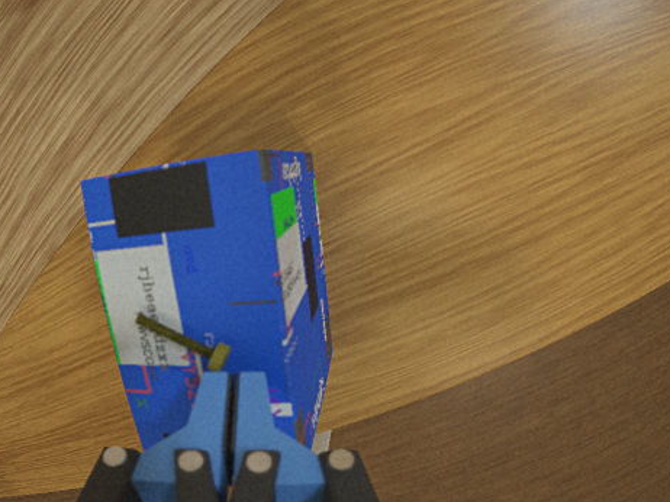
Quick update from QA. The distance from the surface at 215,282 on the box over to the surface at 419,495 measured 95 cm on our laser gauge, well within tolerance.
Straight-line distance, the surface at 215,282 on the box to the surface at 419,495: 95 cm.
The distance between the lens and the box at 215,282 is 8.5 cm.
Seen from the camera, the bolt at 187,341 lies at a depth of 8.4 cm.
